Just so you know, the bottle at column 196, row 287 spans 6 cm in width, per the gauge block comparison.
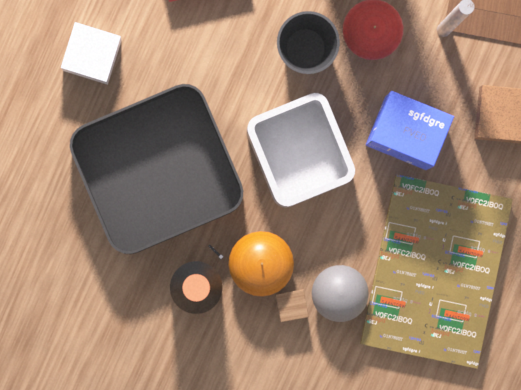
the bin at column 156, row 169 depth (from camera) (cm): 378
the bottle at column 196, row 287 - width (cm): 6
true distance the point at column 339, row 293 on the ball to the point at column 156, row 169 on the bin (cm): 27
